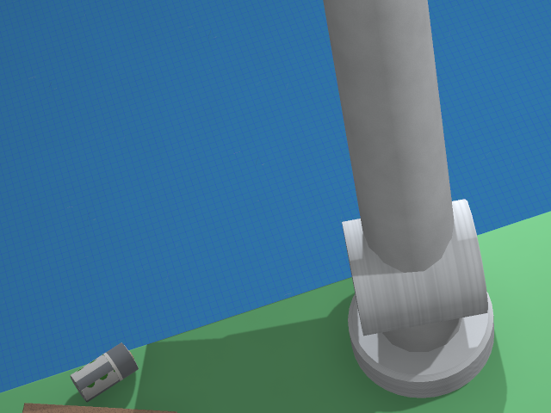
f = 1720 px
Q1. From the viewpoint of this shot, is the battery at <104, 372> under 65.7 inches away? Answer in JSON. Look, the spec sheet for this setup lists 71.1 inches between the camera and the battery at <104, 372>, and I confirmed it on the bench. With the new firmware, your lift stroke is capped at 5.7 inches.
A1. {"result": false}

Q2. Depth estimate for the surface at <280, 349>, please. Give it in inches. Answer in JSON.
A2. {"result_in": 72}

